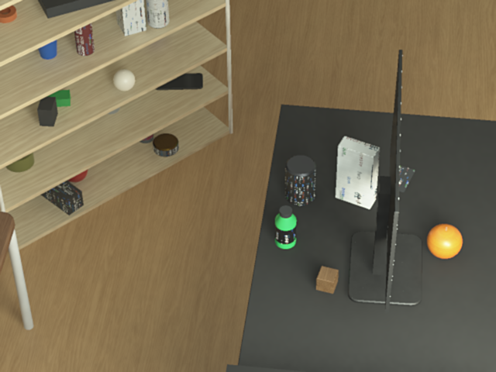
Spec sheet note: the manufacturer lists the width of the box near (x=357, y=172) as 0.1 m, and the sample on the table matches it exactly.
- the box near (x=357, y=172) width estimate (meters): 0.1
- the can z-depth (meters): 3.32
